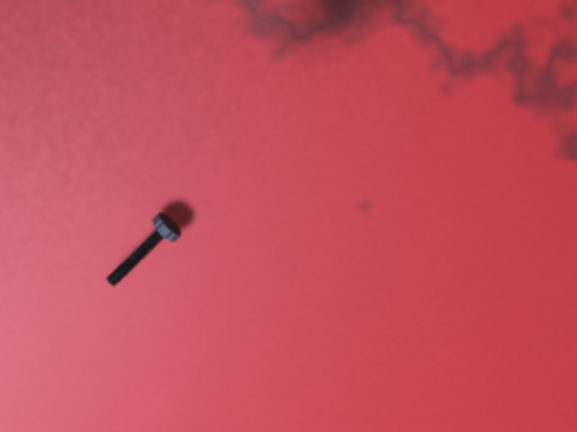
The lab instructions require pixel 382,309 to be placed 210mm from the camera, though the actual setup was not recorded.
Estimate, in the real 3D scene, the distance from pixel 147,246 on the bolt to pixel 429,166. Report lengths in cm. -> ~6.6 cm.
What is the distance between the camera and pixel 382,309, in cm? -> ~18.4 cm.
